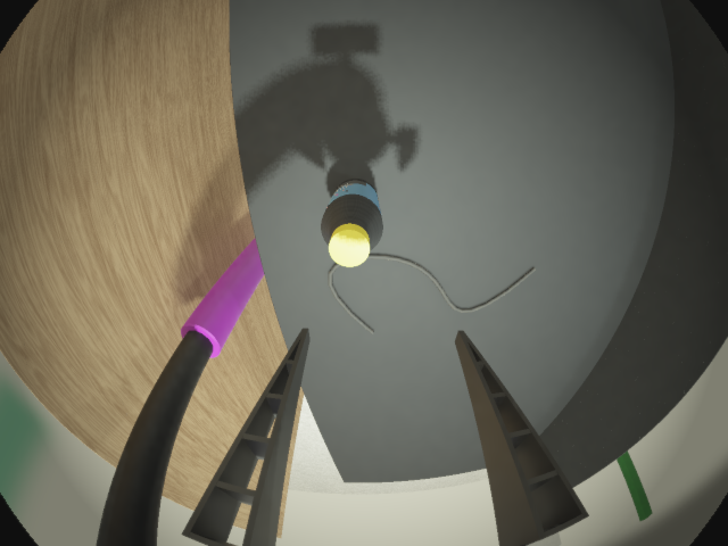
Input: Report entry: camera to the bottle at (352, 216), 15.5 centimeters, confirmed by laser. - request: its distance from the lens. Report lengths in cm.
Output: From what you told me, 15.5 centimeters.
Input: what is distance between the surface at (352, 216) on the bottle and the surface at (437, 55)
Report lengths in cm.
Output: It comes to 17.1 centimeters.
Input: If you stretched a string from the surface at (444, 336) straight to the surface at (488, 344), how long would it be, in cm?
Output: 7.5 centimeters
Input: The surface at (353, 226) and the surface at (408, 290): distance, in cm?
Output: I get 16.1 centimeters.
